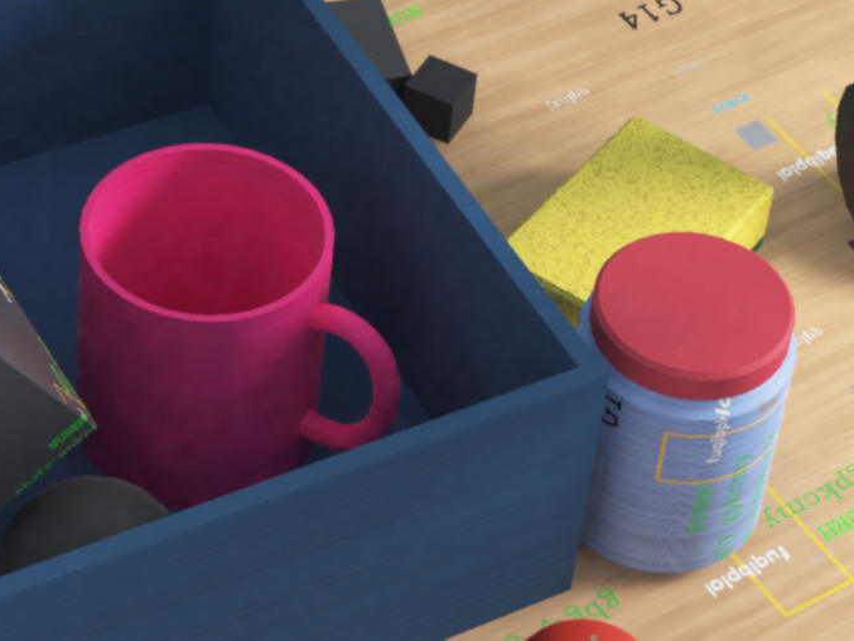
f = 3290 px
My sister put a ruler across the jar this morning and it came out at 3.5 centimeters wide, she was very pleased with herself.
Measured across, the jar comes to 3.5 centimeters.
